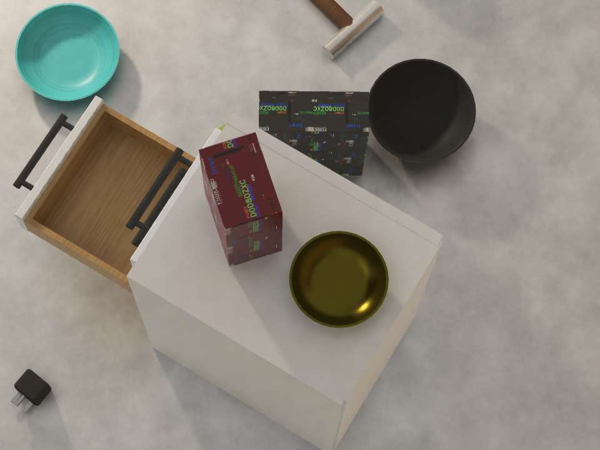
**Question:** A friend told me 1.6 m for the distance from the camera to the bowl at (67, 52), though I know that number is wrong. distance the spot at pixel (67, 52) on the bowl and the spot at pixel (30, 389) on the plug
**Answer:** They're about 0.54 m apart.

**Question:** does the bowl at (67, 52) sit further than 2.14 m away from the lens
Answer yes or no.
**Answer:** Yes

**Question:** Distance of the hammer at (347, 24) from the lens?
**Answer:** 2.59 m.

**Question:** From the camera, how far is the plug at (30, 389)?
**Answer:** It's roughly 2.41 m from the lens.

